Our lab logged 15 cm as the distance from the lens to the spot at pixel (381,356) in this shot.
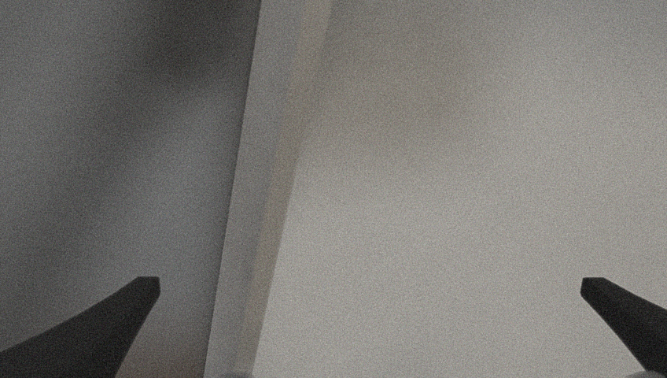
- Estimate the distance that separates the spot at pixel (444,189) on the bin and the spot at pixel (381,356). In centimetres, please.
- roughly 5.9 cm
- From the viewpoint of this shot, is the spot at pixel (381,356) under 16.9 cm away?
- yes
